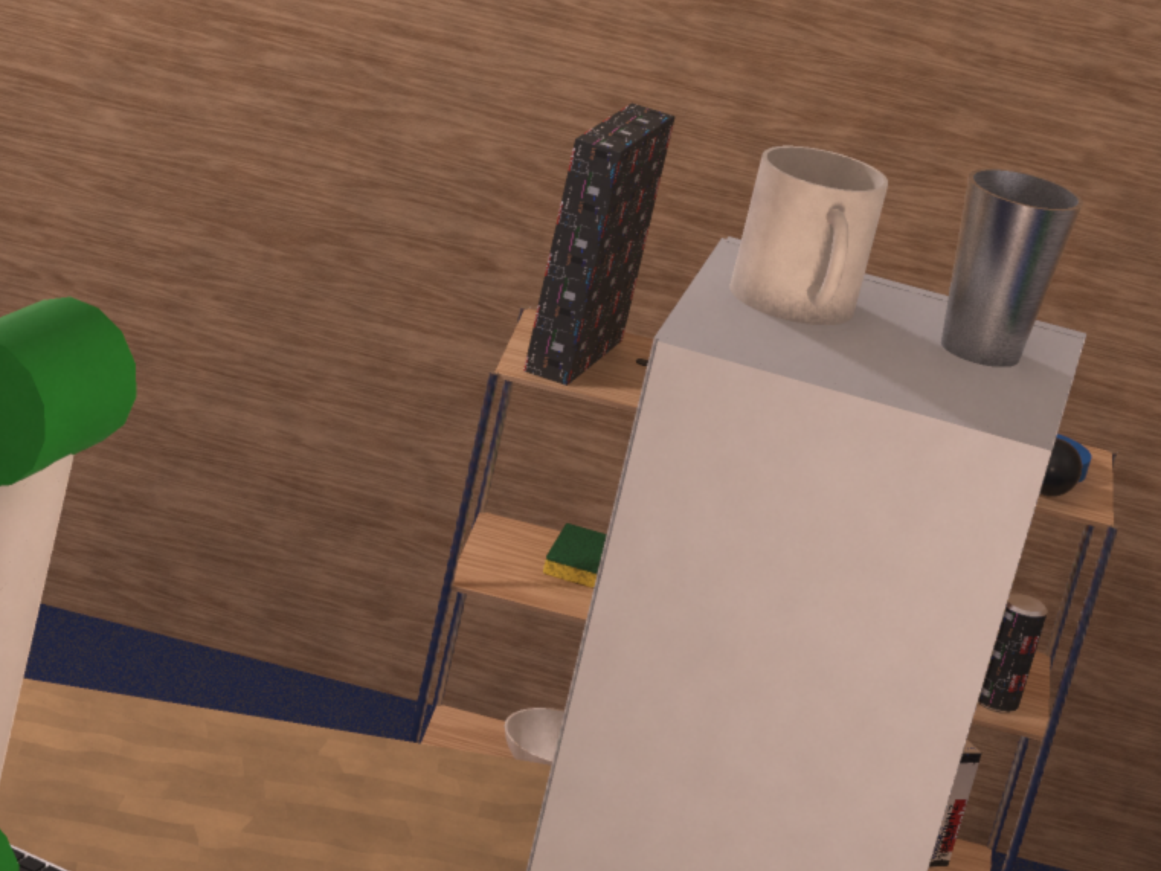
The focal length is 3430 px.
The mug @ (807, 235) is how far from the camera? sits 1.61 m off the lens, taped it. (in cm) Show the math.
Distance: about 161.0 cm (as stated)
So the depth is 161.0 cm.
